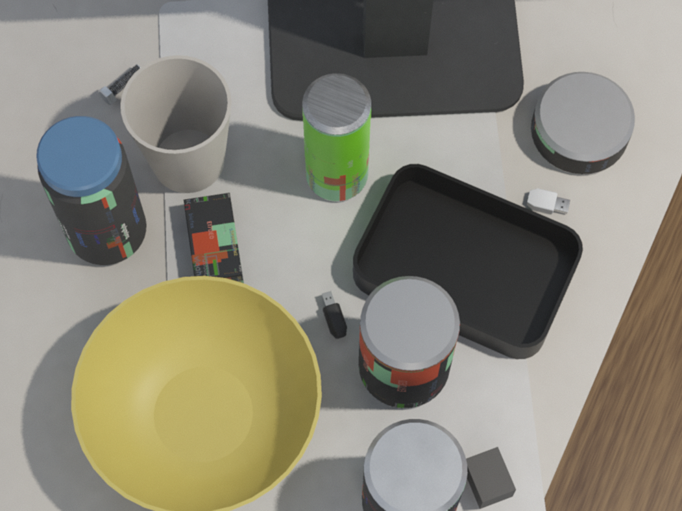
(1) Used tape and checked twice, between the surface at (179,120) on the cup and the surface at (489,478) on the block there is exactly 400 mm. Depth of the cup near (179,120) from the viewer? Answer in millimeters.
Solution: 1253 mm
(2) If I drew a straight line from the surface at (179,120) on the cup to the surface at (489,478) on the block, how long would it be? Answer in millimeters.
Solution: 400 mm
